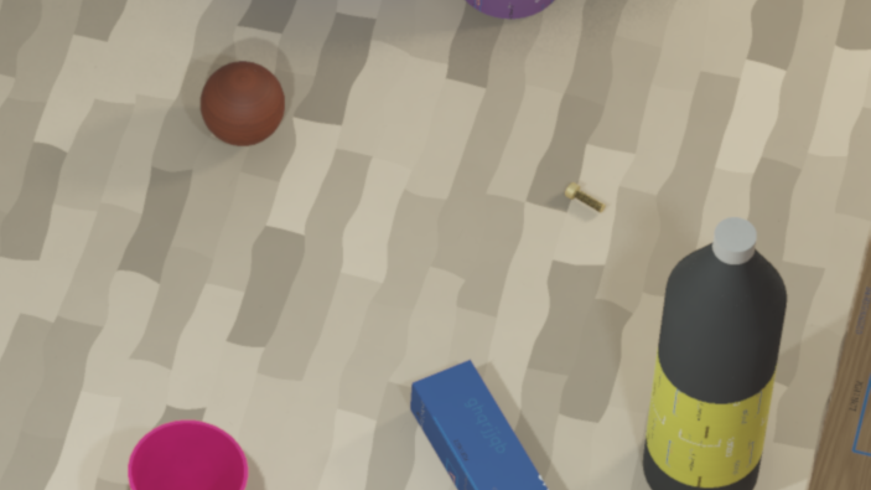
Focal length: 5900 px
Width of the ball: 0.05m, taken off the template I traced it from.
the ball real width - 0.05m
